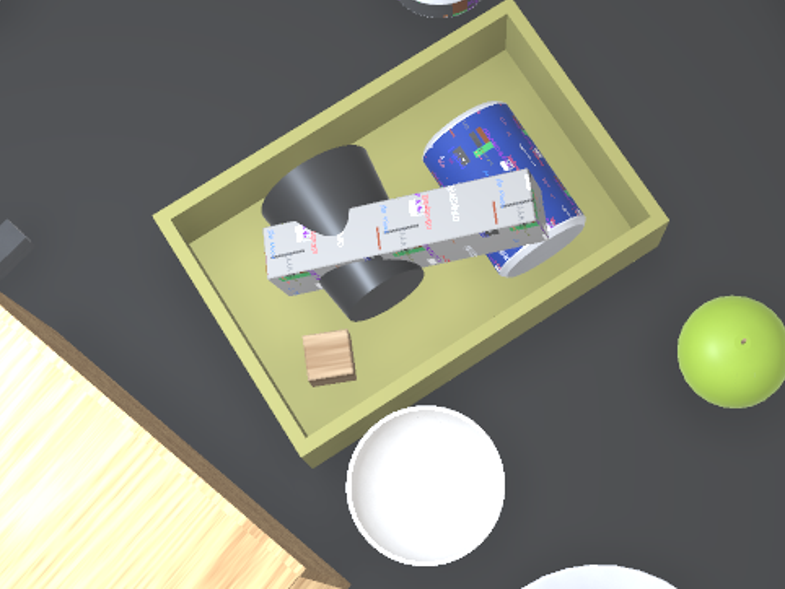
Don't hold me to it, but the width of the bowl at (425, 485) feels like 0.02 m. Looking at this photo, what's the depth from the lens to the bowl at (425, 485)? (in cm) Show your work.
True span ≈ 10.9 cm
Edge pixels: (347, 485), (504, 485)
Apparent span = 504 − 347 = 157 px
Focal length ≈ 1560 px
Depth = focal length × true span ÷ apparent span = 1560 × 10.9 ÷ 157 = 108.3 cm
